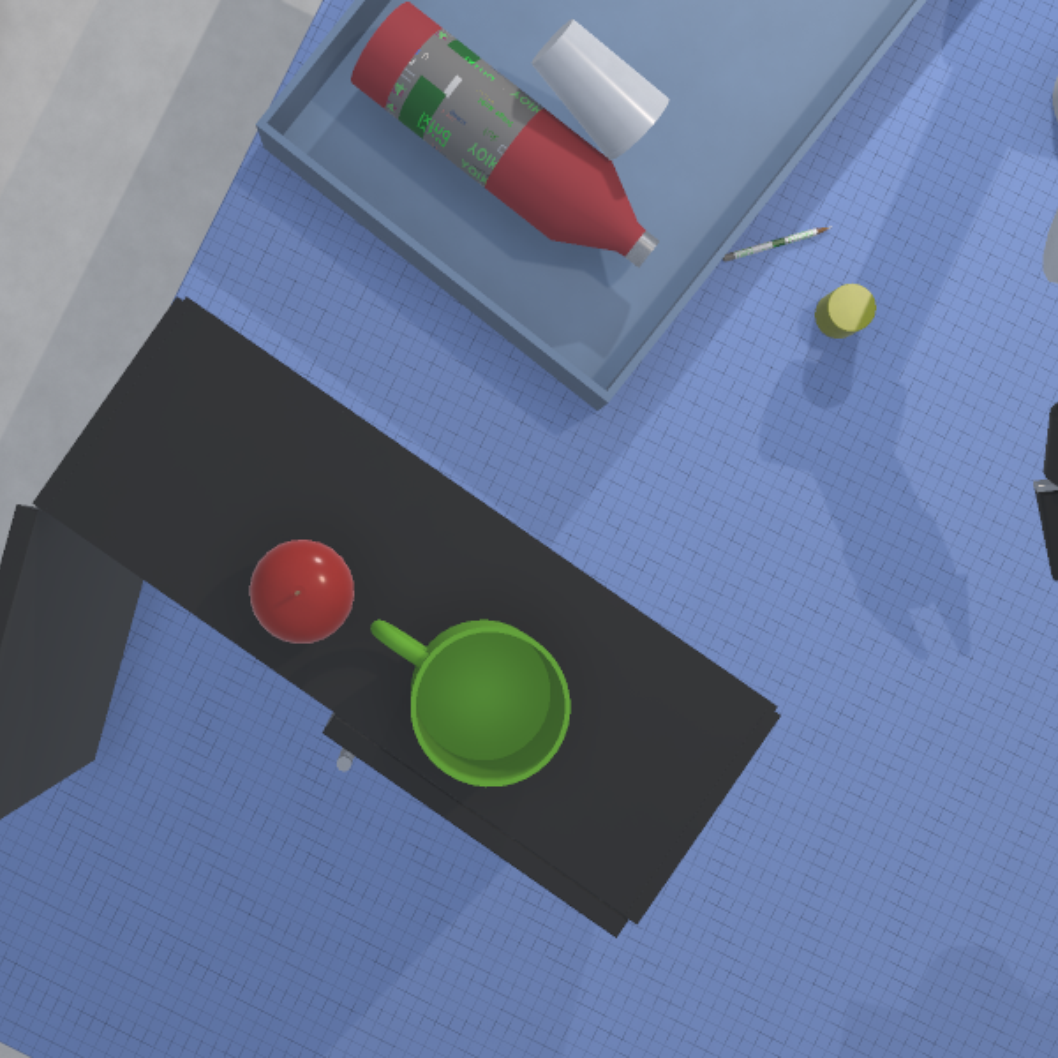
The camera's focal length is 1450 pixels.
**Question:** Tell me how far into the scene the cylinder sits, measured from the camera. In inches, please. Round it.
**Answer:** Around 52 in

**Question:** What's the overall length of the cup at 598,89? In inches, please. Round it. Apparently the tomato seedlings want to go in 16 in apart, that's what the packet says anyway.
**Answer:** Around 4 in

